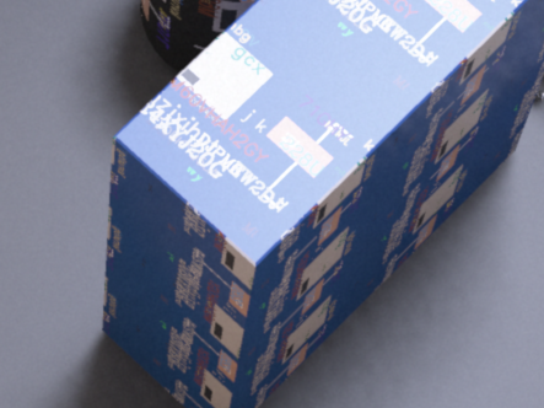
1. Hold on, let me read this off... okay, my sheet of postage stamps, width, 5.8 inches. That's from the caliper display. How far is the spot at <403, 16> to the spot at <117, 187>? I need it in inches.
about 4.2 inches
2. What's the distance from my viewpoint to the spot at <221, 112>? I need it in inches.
about 39.1 inches
